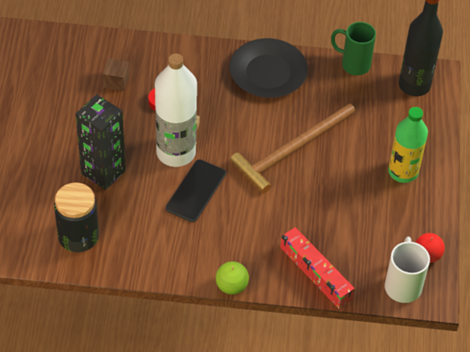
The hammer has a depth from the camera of 3.13 m.
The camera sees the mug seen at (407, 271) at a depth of 2.97 m.
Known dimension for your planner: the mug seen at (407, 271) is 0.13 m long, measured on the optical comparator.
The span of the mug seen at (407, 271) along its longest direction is 0.13 m.
